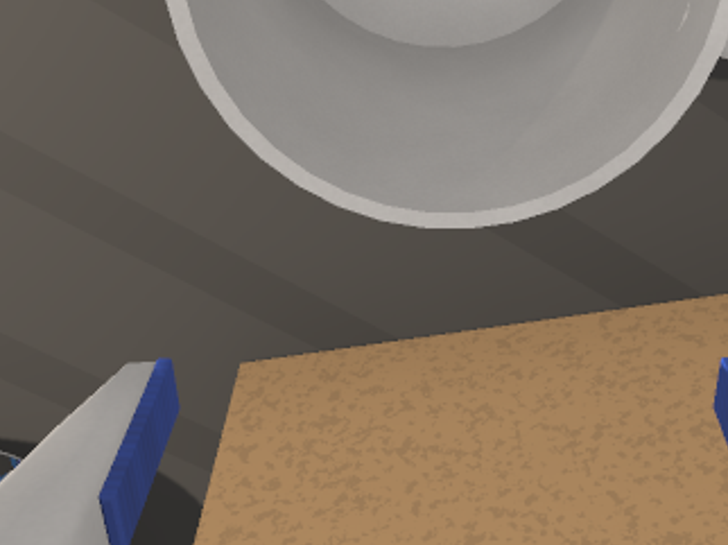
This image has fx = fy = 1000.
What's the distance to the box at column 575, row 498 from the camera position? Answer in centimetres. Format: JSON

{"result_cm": 22.2}

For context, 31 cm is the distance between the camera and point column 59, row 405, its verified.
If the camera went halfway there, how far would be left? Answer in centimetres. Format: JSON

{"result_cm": 15.5}

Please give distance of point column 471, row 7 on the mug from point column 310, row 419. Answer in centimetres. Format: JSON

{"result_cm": 11.4}

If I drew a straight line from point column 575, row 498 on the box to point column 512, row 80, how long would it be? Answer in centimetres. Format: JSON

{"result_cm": 9.4}

